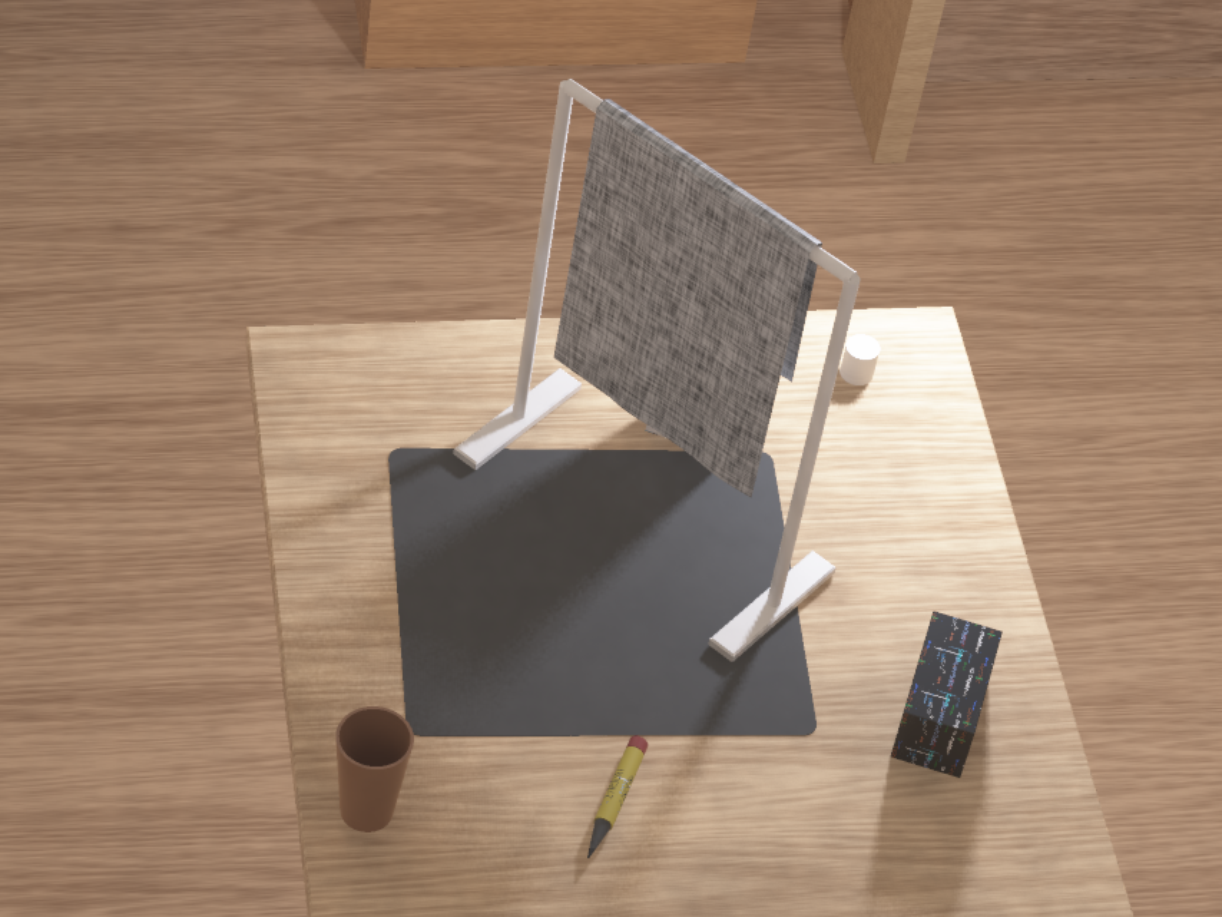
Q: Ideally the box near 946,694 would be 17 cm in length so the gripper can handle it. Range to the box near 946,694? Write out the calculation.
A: Physical size ≈ 14.4 cm
Endpoints: (926, 766), (968, 622)
Apparent size = sqrt((968 - 926)^2 + (766 - 622)^2) = 150 px
Focal length ≈ 3440 px
Distance = focal length * physical size / apparent size = 3440 * 14.4 / 150 = 330.2 cm
